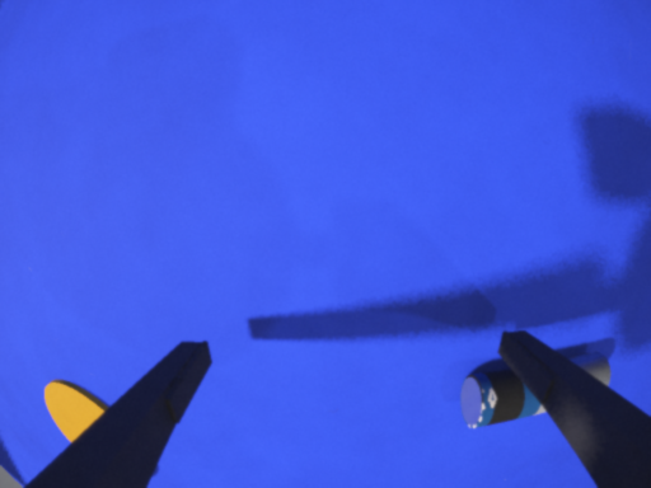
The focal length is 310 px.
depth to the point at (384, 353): 10.1 centimeters
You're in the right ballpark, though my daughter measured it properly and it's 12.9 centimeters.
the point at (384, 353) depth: 12.9 centimeters
